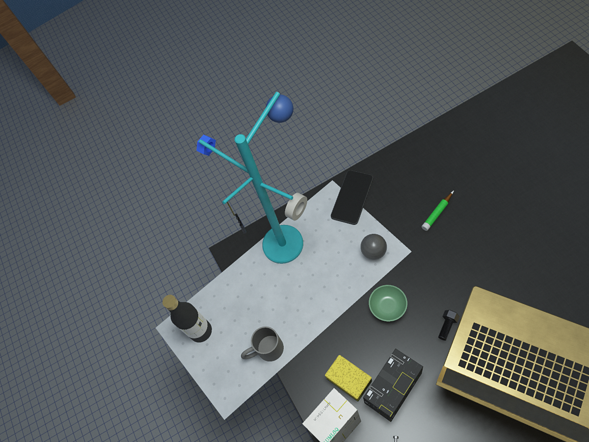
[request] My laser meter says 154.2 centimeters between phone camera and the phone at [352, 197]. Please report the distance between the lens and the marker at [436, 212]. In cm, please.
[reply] 147.3 centimeters
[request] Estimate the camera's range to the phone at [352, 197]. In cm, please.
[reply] 154.2 centimeters
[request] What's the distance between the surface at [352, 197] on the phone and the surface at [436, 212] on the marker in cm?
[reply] 22.6 centimeters
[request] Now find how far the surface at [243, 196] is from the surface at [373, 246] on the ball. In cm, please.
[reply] 105 centimeters
